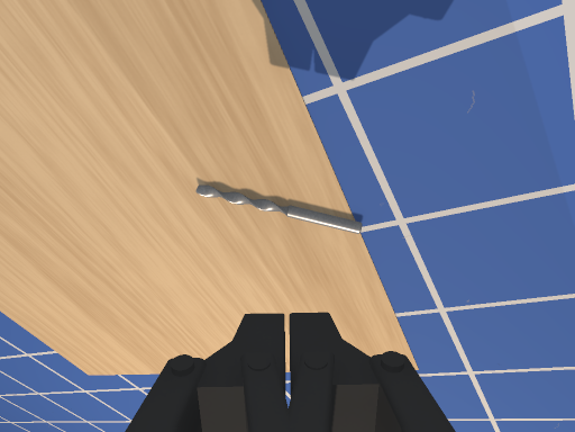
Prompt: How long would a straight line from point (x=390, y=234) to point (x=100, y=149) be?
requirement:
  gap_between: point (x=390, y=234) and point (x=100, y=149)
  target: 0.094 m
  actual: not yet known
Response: 0.107 m

